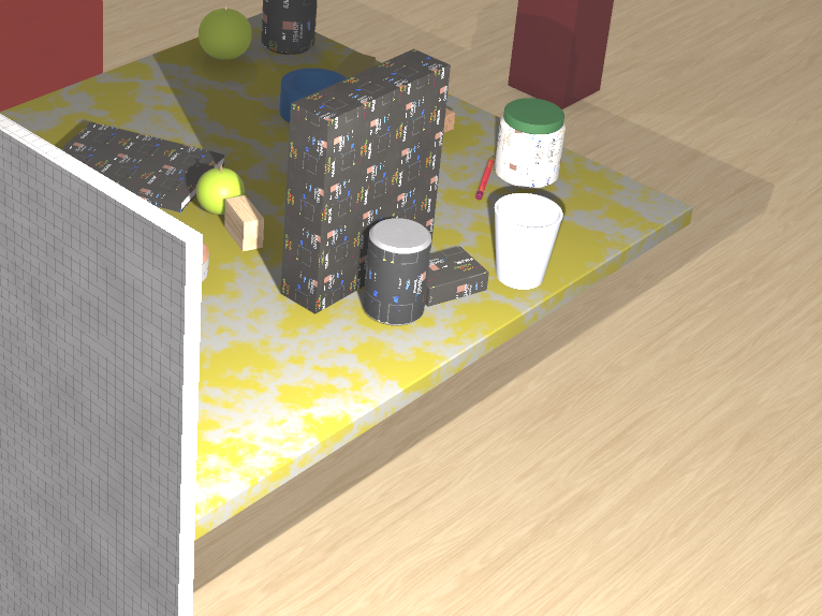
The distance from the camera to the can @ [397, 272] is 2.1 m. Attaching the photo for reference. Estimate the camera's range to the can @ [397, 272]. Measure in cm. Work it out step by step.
Depth: about 210.0 cm (given)
No estimate is needed, so the answer is 210.0 cm.
